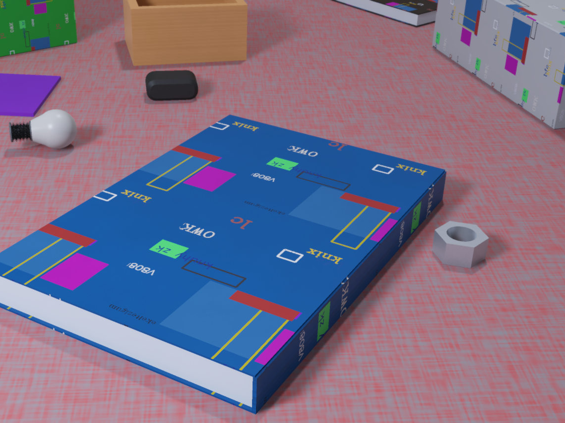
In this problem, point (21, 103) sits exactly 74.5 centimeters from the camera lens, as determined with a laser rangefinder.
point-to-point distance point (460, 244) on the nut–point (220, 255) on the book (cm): 15.1
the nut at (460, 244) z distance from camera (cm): 54.1
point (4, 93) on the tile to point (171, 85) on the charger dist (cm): 14.8
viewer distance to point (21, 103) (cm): 74.5
